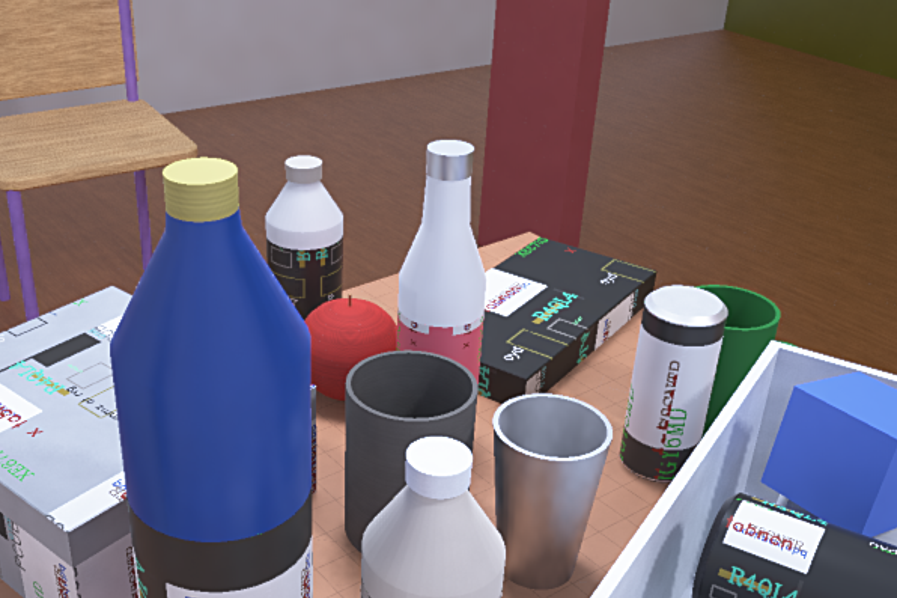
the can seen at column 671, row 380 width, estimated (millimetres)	50
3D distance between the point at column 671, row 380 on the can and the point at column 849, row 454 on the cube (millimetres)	151
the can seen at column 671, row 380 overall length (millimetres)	138
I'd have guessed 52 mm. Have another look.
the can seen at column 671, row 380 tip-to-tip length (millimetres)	138
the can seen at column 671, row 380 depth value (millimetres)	705
